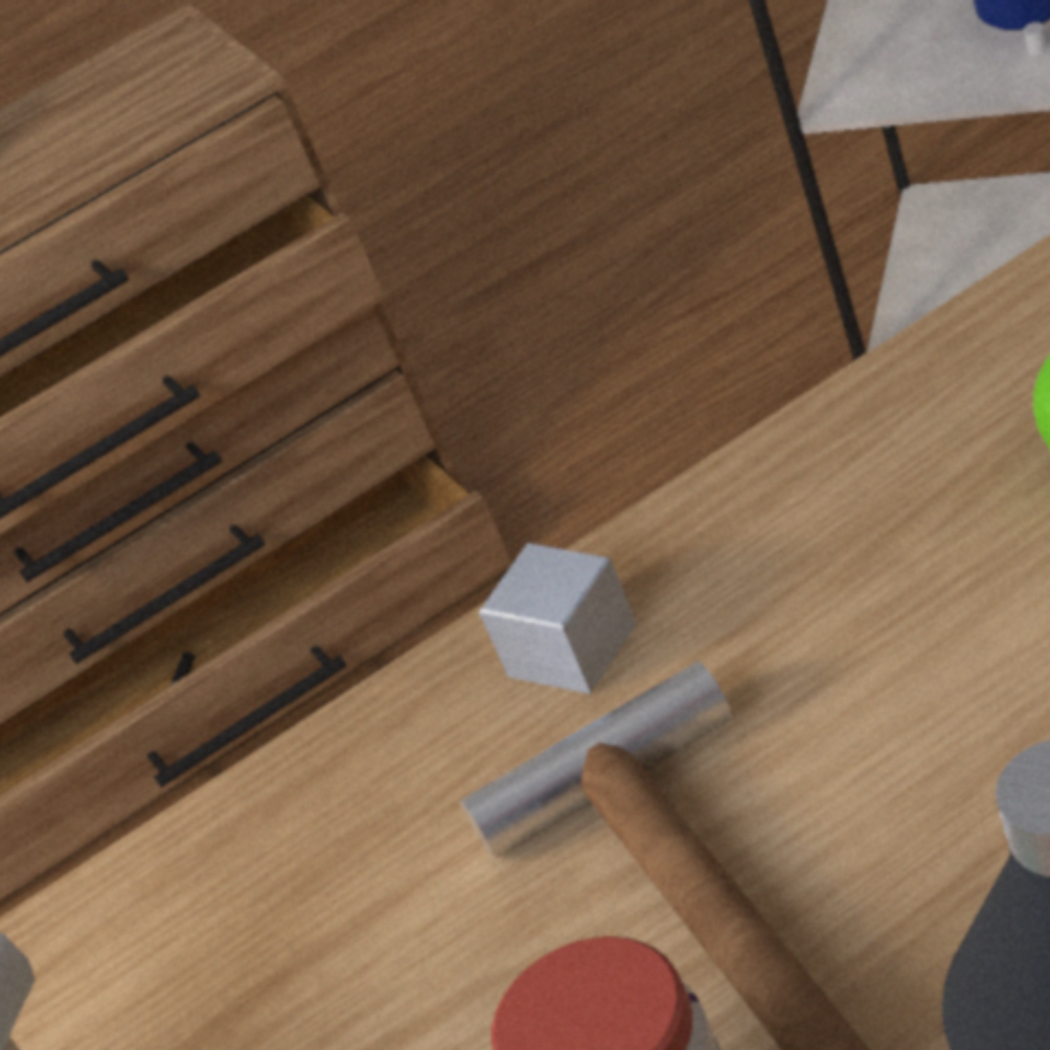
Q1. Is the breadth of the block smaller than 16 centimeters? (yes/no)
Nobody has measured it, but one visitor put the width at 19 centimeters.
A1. Yes

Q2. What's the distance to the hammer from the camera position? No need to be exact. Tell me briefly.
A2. About 105 centimeters from the camera.

